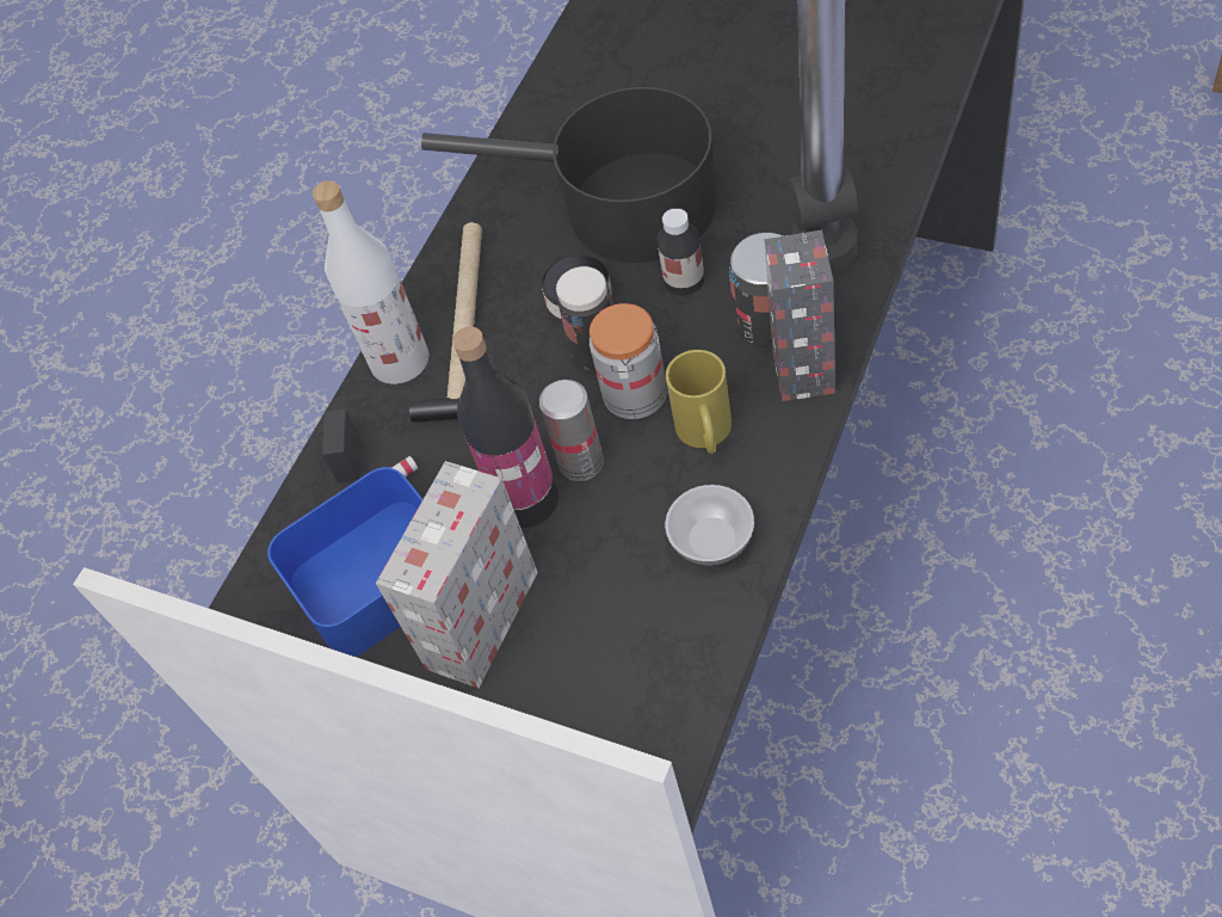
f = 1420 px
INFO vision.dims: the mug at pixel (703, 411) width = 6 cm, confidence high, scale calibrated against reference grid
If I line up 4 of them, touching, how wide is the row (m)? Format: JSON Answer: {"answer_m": 0.24}
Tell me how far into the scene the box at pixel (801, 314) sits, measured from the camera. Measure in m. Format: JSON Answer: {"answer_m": 1.45}
